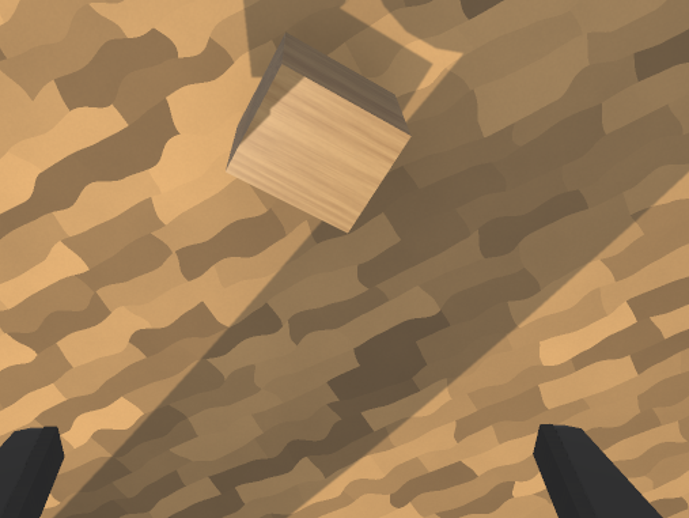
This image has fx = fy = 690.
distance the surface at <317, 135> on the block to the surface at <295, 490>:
16.1 centimetres
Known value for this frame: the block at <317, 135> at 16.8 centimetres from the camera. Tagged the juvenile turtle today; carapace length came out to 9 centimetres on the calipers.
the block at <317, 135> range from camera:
16.8 centimetres
